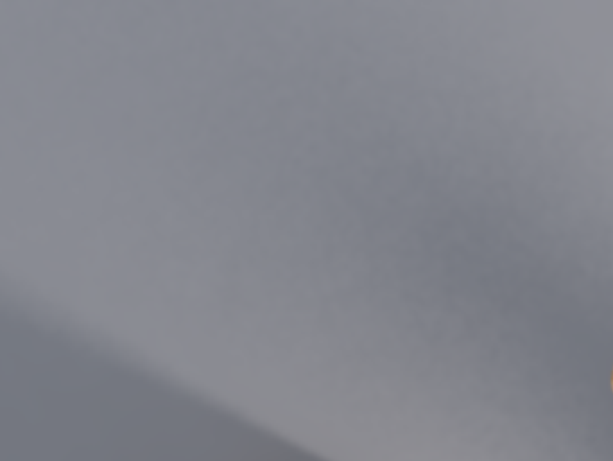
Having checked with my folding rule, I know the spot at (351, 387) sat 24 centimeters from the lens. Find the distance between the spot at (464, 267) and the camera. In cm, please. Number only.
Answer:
23.6
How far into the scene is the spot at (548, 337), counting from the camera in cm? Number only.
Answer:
24.7
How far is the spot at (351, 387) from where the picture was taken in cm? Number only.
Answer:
24
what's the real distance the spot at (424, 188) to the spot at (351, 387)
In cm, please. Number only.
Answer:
5.1
